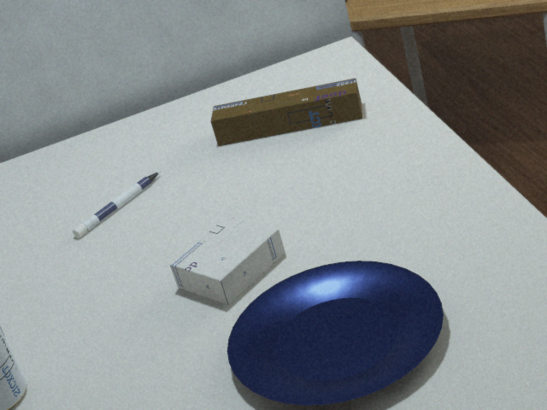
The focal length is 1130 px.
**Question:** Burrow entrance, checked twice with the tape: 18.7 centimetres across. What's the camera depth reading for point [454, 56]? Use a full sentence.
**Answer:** The range from the camera to point [454, 56] is 299.2 centimetres.

